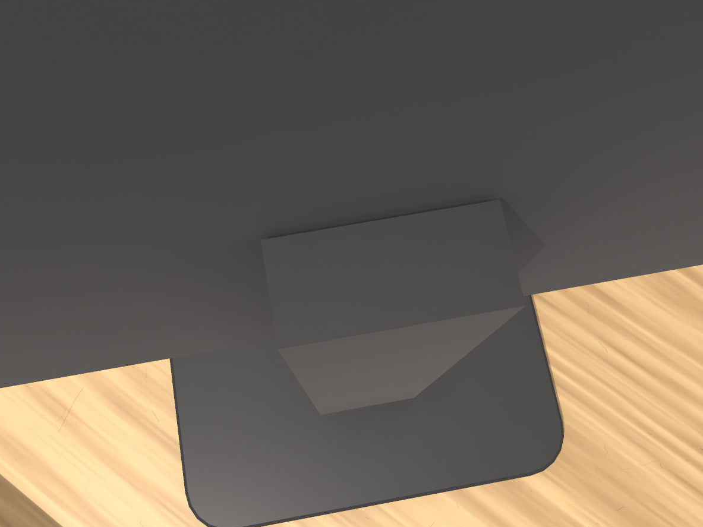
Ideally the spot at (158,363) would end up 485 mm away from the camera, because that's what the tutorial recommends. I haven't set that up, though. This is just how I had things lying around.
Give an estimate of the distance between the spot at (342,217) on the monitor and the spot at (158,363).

~303 mm

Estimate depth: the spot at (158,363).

~433 mm

